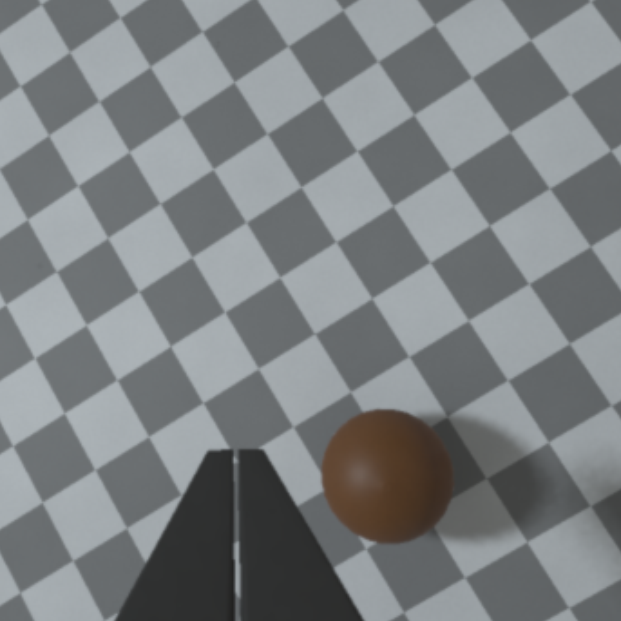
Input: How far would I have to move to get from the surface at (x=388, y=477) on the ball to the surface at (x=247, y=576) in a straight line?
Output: 65 mm.
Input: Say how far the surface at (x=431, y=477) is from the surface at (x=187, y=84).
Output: 117 mm.
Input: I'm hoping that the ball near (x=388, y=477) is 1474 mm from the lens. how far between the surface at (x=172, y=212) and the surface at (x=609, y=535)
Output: 131 mm.
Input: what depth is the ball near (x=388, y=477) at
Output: 162 mm.
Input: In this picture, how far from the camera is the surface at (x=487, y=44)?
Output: 192 mm.
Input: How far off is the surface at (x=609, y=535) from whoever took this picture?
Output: 186 mm.
